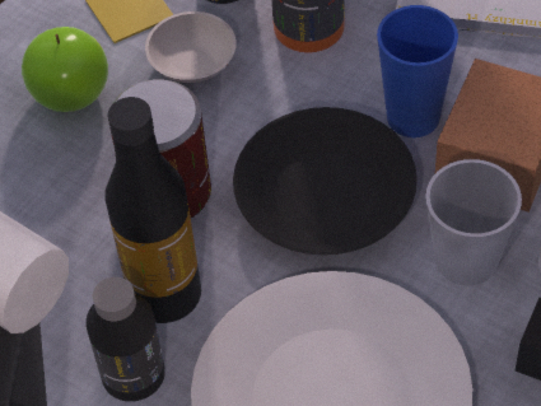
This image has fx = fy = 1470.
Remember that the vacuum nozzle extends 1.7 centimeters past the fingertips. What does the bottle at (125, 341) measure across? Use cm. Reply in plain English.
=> Something like 4.8 cm.
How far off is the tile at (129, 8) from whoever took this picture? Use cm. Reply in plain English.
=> 138.4 cm.
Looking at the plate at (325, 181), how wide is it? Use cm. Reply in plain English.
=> It measures about 15.4 cm.
